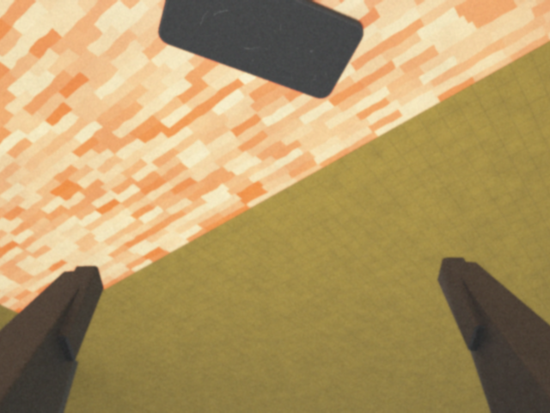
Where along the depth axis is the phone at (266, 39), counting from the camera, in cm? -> 36.5
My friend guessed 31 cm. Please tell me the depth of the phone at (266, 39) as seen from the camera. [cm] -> 36.5
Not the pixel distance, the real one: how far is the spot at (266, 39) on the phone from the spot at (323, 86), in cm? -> 6.2
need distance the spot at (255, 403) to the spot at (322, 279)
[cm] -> 114.3
